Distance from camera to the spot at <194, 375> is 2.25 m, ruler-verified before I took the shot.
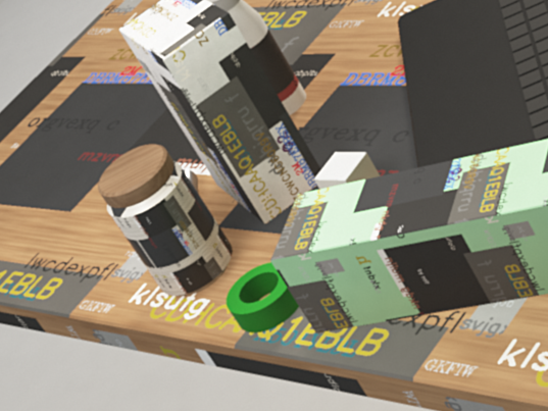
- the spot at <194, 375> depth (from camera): 2.25 m
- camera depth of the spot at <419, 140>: 1.1 m
